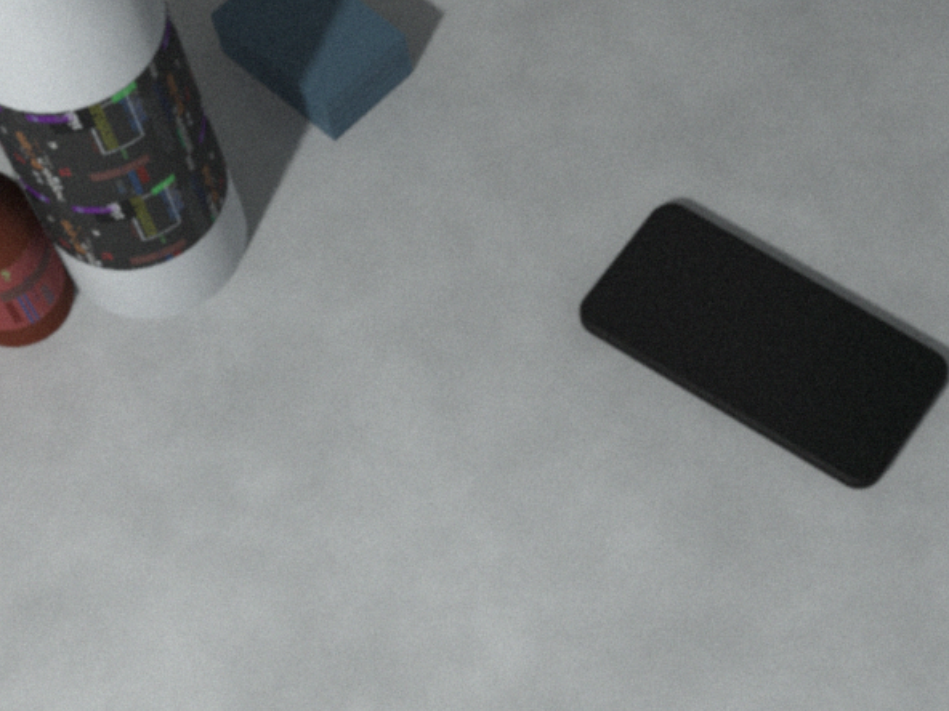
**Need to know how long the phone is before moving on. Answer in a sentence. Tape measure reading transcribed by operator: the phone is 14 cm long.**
It's 14 cm, as stated.

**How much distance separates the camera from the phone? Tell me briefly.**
88.2 cm from the camera.

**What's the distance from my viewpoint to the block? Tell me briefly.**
91.7 cm.

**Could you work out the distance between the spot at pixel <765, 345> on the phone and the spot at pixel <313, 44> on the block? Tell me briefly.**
22.9 cm

